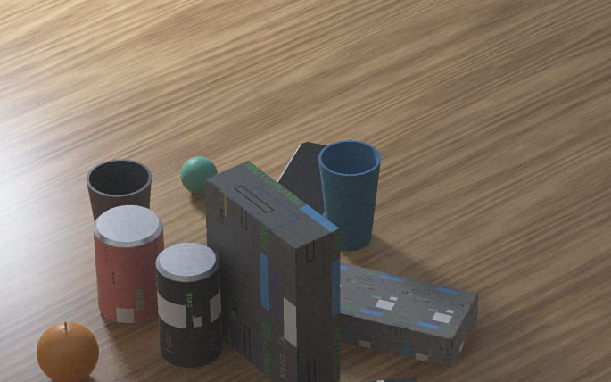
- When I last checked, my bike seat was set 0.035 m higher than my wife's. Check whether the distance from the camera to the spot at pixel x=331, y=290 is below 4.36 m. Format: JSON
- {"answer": true}
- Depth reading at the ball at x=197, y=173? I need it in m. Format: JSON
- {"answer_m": 3.1}
